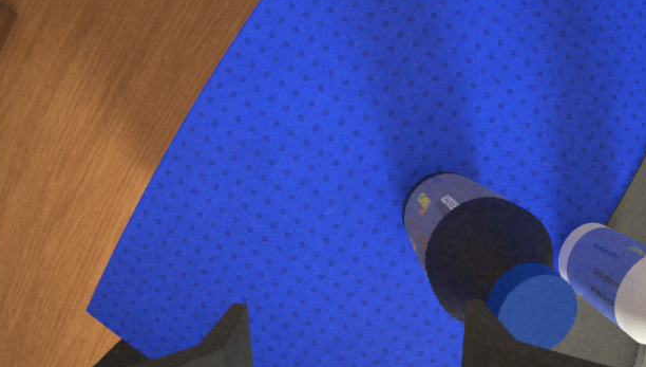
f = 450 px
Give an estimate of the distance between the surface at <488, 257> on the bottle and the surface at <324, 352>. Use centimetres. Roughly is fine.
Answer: ~20 cm
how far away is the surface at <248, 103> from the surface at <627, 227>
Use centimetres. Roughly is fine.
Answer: 30 cm
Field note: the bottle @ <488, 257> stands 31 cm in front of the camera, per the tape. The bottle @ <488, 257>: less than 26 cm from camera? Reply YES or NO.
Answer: NO.
